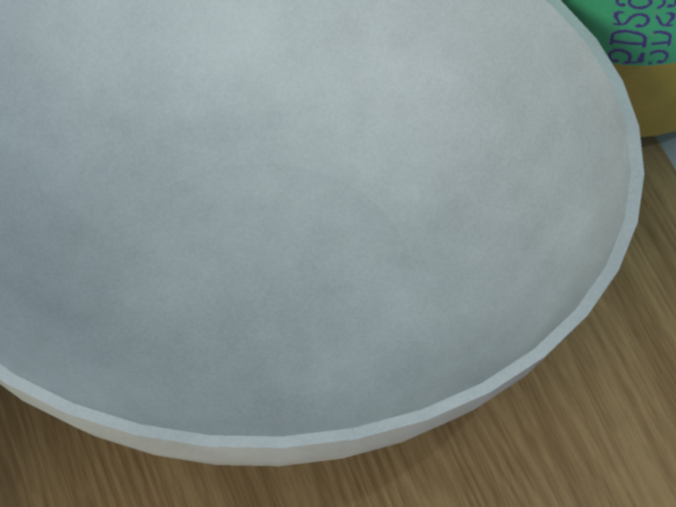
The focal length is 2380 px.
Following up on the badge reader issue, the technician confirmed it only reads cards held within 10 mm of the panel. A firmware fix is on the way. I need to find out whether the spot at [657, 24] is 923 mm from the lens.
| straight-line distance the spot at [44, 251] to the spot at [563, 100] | 133 mm |
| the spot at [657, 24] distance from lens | 590 mm |
